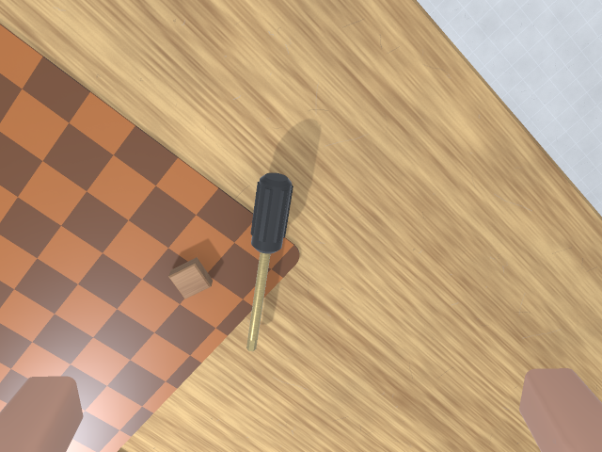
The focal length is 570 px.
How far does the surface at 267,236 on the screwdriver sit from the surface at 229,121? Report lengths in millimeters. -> approx. 75 millimetres
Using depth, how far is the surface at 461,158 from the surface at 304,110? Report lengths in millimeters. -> approx. 106 millimetres
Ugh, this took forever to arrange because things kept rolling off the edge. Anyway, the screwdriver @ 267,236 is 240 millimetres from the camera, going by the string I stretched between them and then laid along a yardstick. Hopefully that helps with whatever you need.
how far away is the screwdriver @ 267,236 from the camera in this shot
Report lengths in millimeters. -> 240 millimetres
